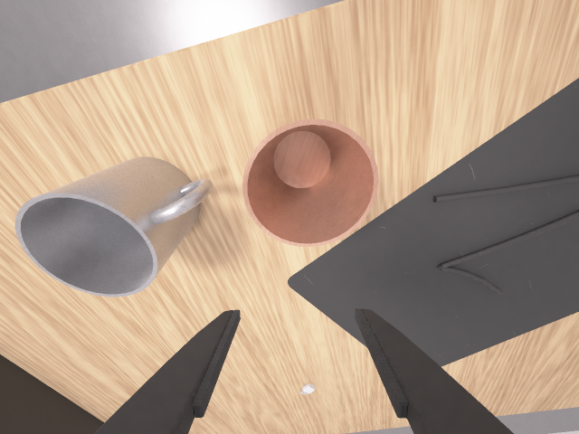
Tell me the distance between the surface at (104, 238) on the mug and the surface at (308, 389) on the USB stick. 419 millimetres.
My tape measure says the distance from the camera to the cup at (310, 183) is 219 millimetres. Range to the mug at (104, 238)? 203 millimetres.
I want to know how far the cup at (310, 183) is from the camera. 219 millimetres.
